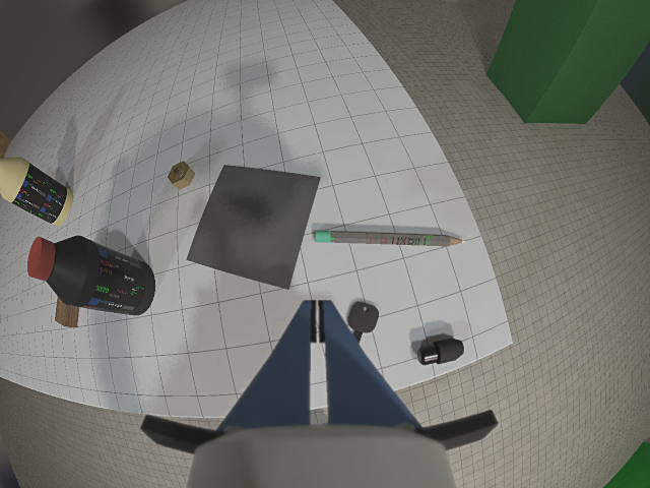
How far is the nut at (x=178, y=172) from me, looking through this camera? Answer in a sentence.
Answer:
Its depth is about 0.245m.
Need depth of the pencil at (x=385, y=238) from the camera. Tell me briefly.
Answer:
0.2m from the camera.
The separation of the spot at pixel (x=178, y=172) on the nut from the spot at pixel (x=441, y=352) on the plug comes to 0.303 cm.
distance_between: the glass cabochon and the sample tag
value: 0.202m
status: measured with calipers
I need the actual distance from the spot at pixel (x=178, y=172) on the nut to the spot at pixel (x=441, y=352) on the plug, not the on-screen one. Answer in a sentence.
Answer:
That 0.303 cm doesn't fit this picture. I'd estimate 0.303m.
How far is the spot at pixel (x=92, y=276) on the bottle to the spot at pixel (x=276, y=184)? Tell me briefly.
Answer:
About 0.179m.
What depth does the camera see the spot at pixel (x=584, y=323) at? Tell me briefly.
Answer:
Estimated at 0.71m.
